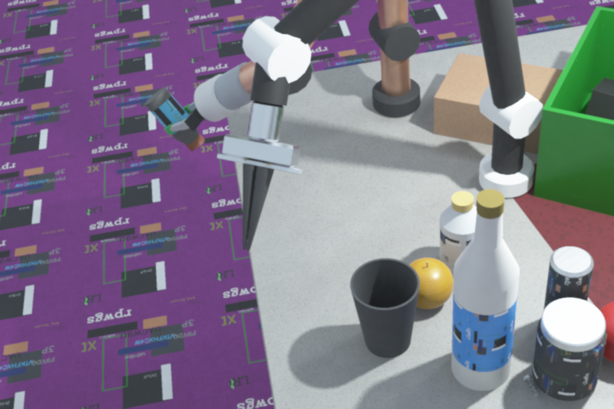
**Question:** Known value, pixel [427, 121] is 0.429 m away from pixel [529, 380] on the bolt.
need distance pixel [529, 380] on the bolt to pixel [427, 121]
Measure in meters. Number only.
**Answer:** 0.429

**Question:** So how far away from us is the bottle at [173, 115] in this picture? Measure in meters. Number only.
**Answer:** 1.097

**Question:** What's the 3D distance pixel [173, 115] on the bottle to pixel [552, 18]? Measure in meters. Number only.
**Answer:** 1.55

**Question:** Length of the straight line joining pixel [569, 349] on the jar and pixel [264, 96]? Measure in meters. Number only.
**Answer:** 0.369

